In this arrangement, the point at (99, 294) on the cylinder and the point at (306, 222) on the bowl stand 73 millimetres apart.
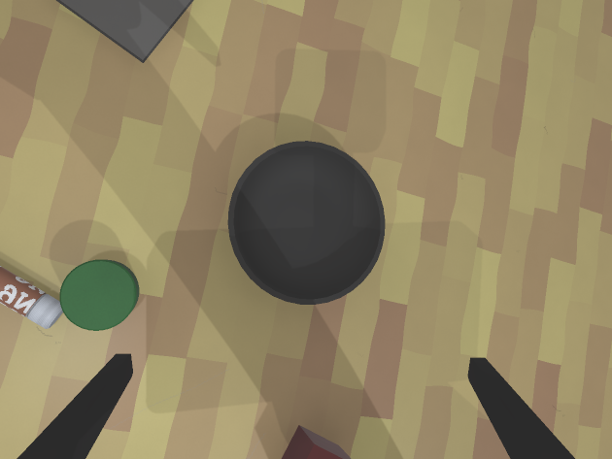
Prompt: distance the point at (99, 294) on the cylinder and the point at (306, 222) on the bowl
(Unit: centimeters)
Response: 7.3 cm

